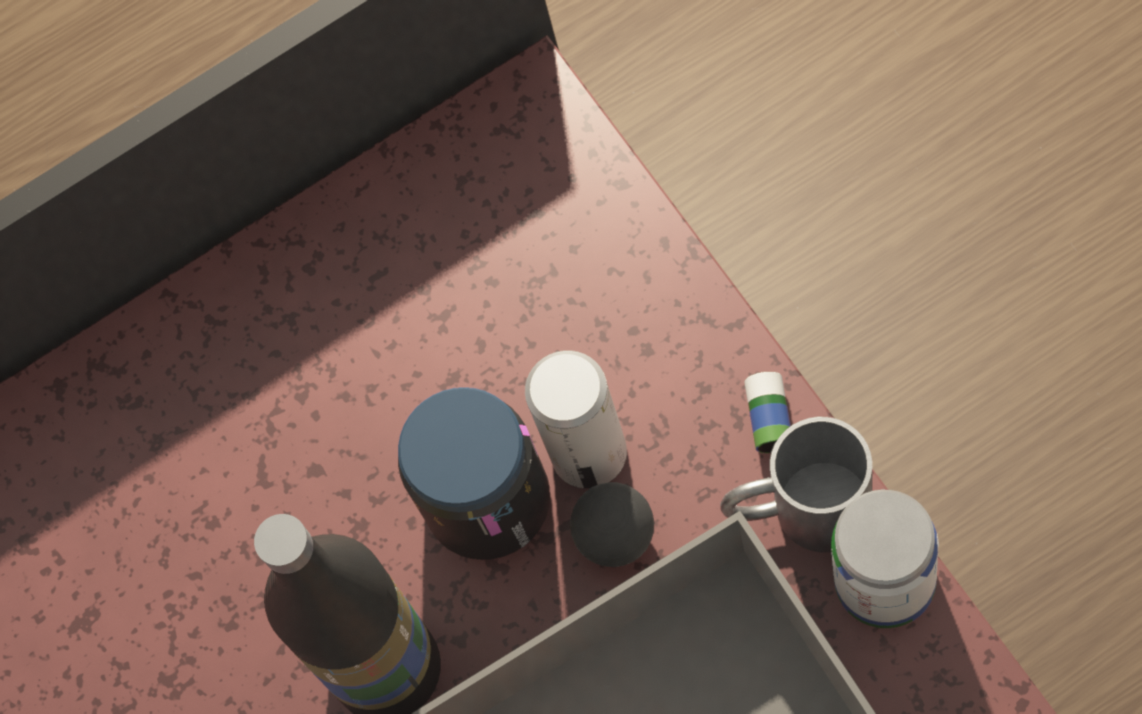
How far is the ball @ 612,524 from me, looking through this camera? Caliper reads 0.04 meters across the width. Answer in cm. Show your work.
True size = 4.0 cm, as given
Opposite edges: (574, 505), (649, 543)
Size in the image = √((649 − 574)² + (543 − 505)²) = 84 px
Focal length ≈ 2400 px
Distance = focal length × true size / size in the image = 2400 × 4.0 / 84 = 114.3 cm
